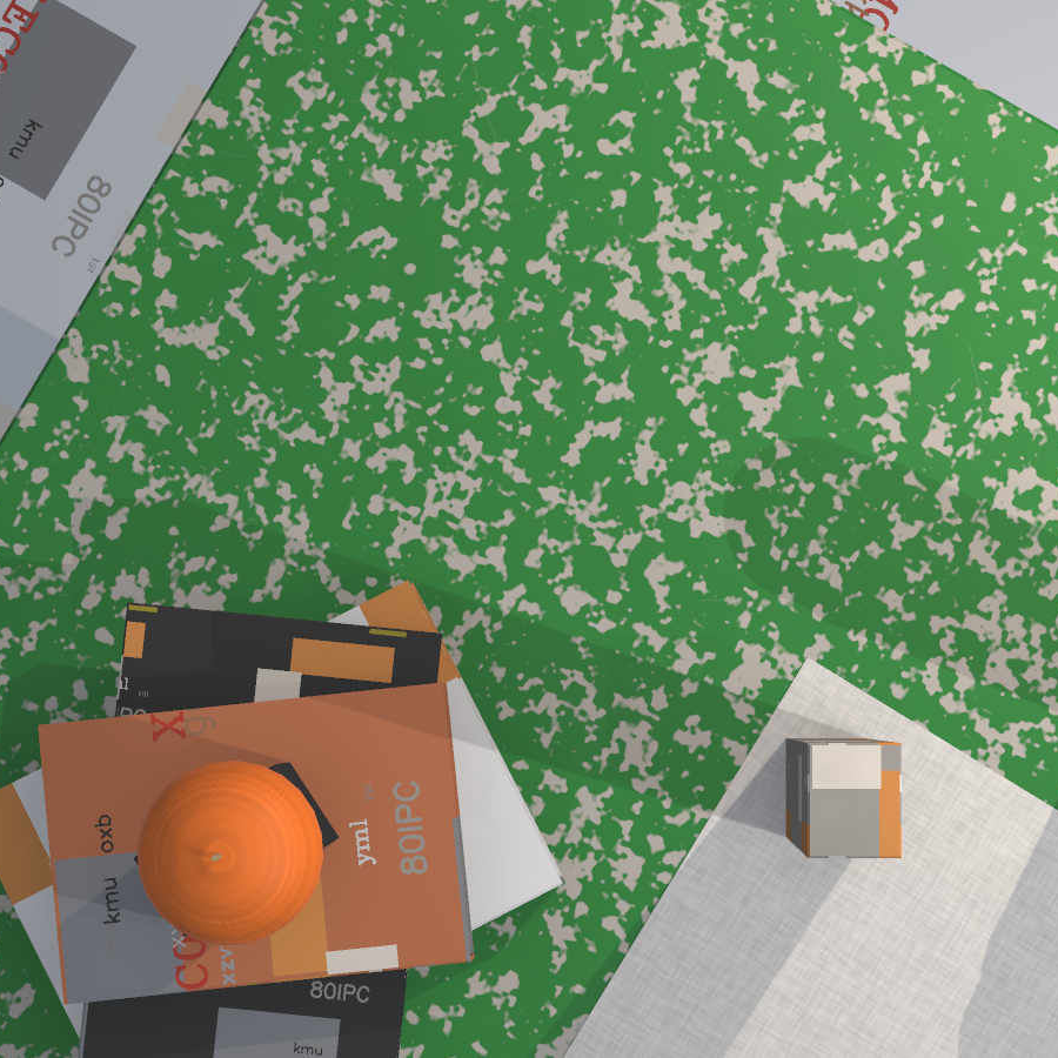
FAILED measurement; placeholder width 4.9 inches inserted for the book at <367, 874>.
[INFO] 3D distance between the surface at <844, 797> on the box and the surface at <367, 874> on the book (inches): 9.3
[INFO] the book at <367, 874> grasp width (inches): 4.7
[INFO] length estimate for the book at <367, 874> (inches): 6.9
